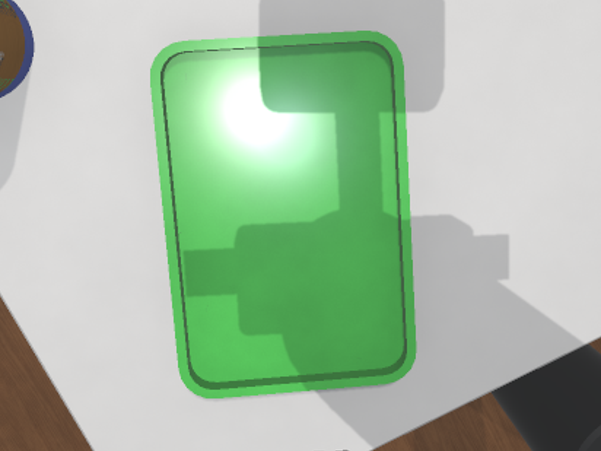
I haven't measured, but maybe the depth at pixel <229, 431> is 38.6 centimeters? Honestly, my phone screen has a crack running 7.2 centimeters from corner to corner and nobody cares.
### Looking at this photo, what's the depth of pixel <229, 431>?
46.3 centimeters.

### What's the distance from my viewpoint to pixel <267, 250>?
44.1 centimeters.

